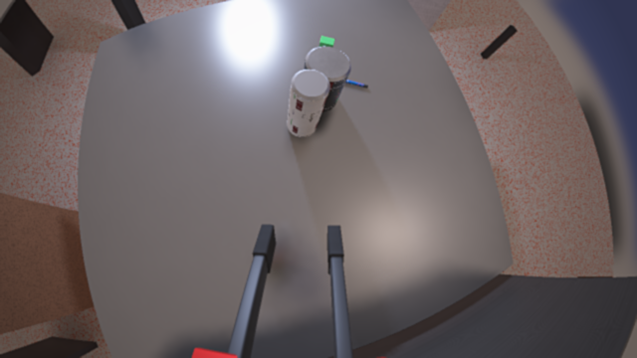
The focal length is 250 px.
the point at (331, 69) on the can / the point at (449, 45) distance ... 195.3 centimeters
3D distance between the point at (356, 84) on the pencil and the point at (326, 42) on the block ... 11.1 centimeters
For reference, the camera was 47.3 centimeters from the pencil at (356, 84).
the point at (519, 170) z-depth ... 148.7 centimeters
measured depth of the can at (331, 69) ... 35 centimeters
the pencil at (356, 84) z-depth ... 47.3 centimeters
